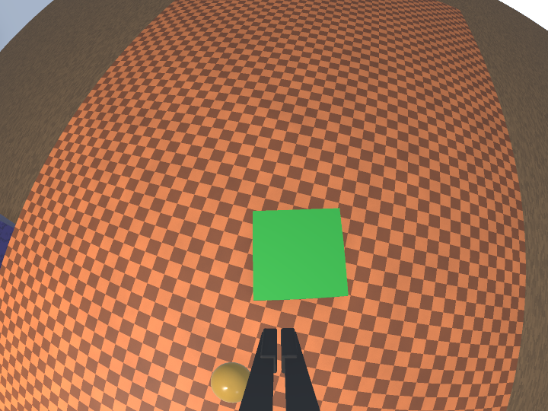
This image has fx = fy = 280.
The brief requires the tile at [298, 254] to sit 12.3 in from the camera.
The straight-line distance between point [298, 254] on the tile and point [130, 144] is 10.7 in.
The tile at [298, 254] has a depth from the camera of 10.9 in.
